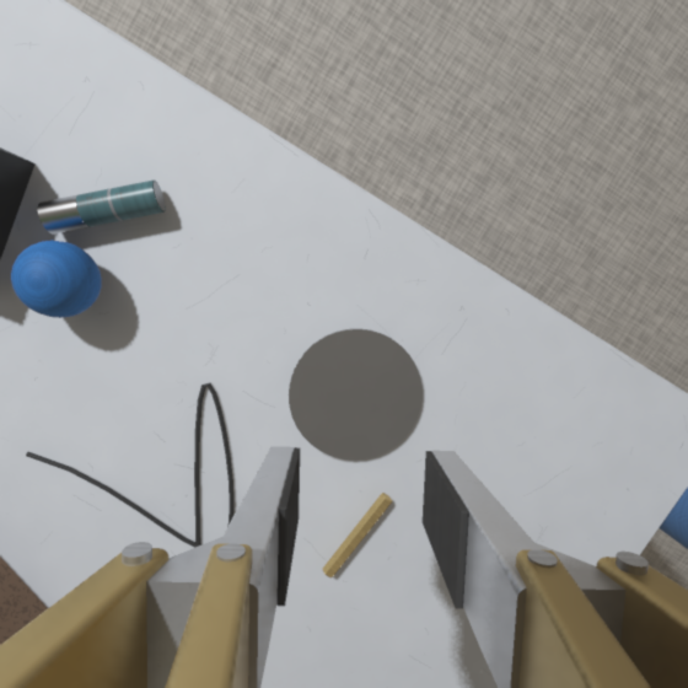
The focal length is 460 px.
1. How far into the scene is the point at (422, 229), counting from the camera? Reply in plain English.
Depth: 28.9 centimetres.
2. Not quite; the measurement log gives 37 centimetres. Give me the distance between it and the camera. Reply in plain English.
That's given as 37 centimetres.
